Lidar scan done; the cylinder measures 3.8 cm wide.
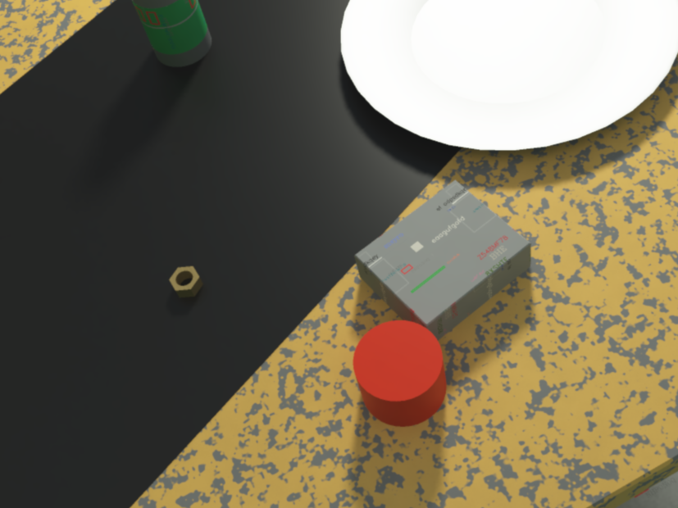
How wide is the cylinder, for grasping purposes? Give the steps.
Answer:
True span = 3.8 cm (as stated)
So the width is 3.8 cm.
